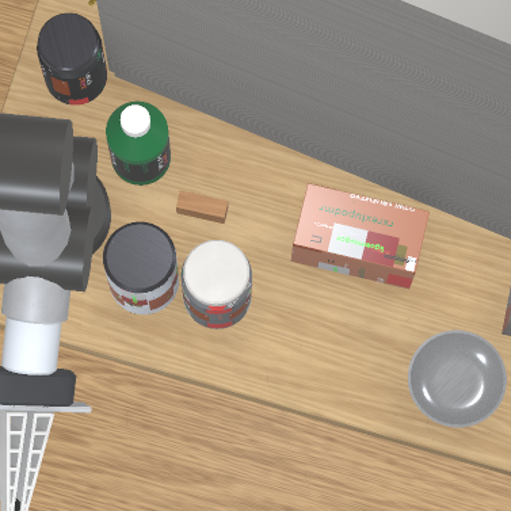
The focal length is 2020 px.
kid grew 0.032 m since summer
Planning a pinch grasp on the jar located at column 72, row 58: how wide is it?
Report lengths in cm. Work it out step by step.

Distance from the camera ≈ 206.2 cm
Edge pixels: (41, 65), (103, 52)
Span in pixels = sqrt((103 - 41)^2 + (65 - 52)^2) = 63 px
True span = distance from the camera * span in pixels / focal length = 206.2 * 63 / 2020 = 6.4 cm
